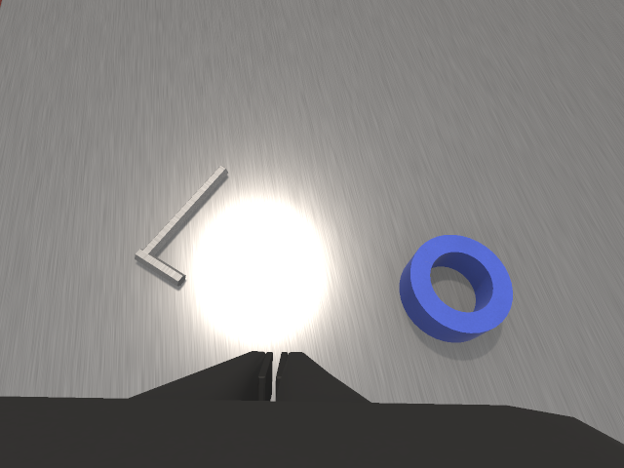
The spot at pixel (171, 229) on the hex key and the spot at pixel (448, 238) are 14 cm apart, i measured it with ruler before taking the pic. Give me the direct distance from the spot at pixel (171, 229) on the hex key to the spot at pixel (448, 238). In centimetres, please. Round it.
14 cm
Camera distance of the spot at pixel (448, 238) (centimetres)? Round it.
roughly 21 cm
